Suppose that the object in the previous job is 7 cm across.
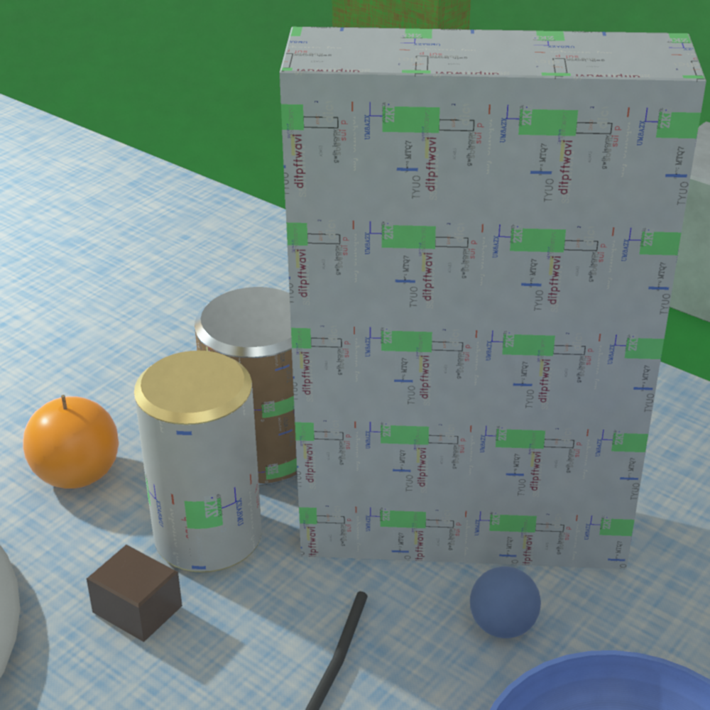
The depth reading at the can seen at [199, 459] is 72.4 cm.
